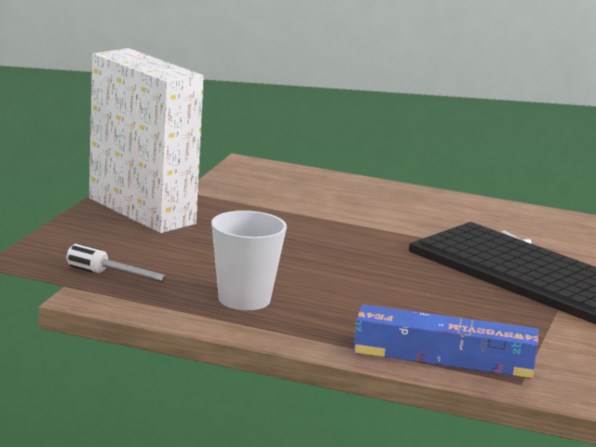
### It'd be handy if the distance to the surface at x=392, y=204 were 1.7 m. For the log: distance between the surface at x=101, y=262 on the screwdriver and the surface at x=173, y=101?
0.23 m

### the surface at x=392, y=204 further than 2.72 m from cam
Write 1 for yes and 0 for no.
0

